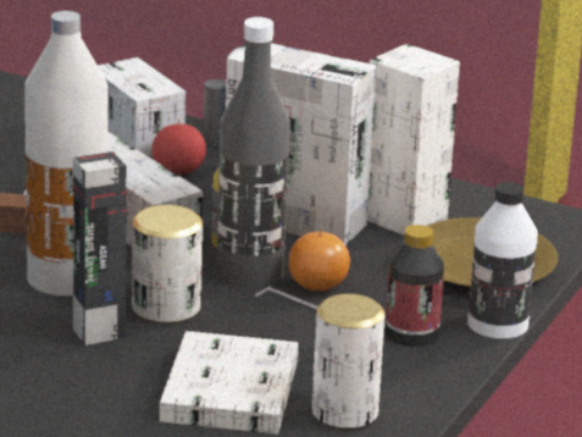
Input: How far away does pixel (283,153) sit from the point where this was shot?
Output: 2.4m
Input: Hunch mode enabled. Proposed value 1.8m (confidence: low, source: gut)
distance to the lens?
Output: 2.4m
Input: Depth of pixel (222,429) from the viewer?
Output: 2.2m
